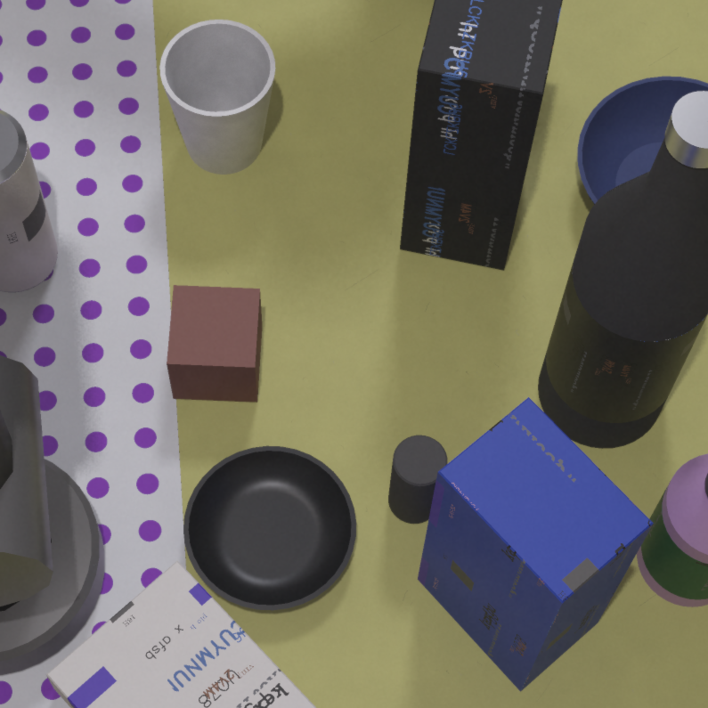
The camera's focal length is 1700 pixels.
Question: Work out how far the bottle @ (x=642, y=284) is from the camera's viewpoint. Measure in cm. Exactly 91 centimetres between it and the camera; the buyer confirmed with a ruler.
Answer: 91 centimetres.

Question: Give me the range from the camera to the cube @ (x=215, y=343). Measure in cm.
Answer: 107 centimetres.

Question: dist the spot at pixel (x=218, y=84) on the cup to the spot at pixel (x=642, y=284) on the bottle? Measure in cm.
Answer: 39 centimetres.

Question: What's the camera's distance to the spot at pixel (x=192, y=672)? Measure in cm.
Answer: 99 centimetres.

